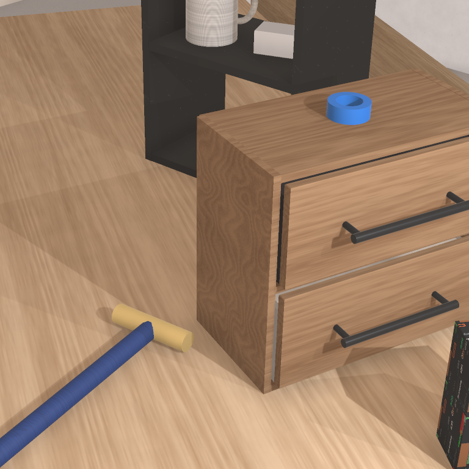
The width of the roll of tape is 5 cm.
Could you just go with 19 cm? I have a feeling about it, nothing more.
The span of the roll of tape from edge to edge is 5 cm.
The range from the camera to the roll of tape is 114 cm.
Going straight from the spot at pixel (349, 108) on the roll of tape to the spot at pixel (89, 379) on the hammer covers 43 cm.
